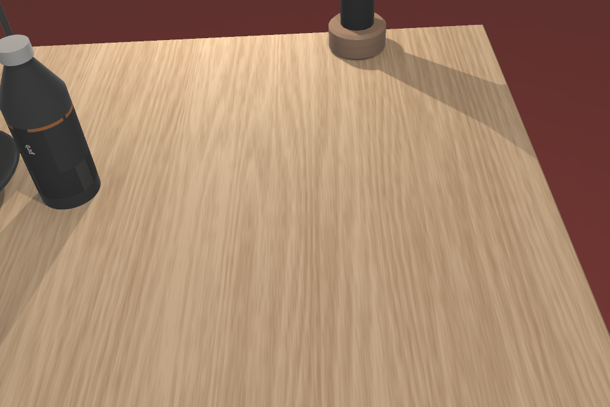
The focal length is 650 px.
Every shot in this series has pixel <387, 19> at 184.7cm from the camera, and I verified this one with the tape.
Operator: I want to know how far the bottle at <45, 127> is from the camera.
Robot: About 44.3cm.
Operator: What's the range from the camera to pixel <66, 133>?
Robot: About 45.7cm.
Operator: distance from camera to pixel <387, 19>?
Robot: 184.7cm.
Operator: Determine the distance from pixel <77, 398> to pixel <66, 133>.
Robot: About 18.3cm.
